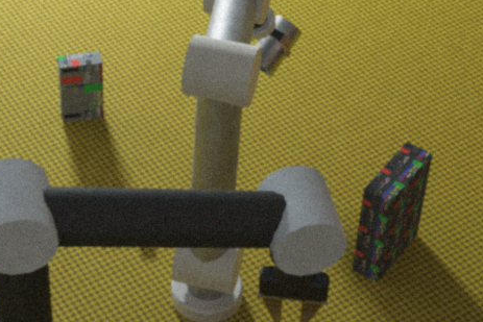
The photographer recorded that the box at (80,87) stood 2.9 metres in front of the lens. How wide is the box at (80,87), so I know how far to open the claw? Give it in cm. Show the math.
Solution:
Depth ≈ 290.0 cm (as stated)
Edge pixels: (60, 87), (102, 85)
Apparent size = √((102 − 60)² + (87 − 85)²) = 42 px
Focal length ≈ 1380 px
Physical size = depth × apparent size / focal length = 290.0 × 42 / 1380 = 8.8 cm
